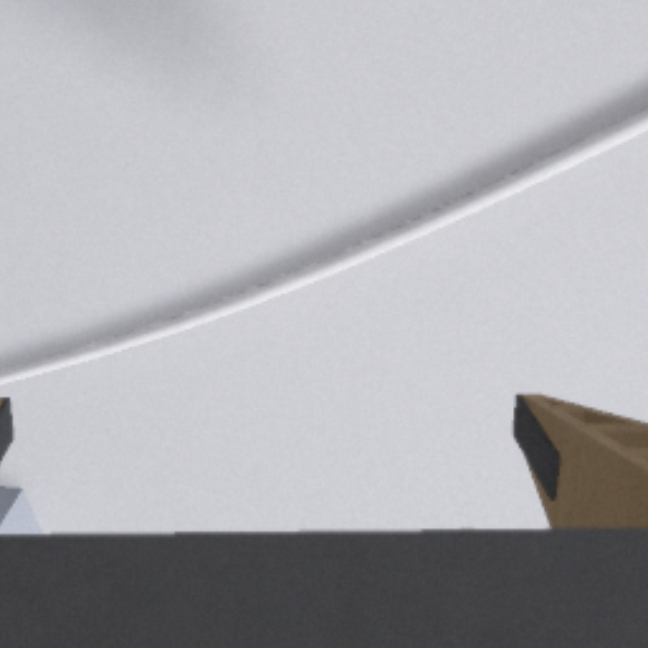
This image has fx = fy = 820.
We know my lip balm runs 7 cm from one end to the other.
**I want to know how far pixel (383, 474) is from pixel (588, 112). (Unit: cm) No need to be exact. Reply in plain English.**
In the real scene, pixel (383, 474) and pixel (588, 112) are separated by 10 cm, point to point.

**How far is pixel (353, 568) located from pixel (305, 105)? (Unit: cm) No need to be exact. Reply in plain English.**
Straight-line distance, pixel (353, 568) to pixel (305, 105): 10 cm.

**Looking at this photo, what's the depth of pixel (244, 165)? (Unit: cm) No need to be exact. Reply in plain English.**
In camera coordinates, pixel (244, 165) has a depth of 15 cm.

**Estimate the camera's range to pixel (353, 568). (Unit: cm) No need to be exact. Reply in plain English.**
The camera is separated from pixel (353, 568) by 6 cm.

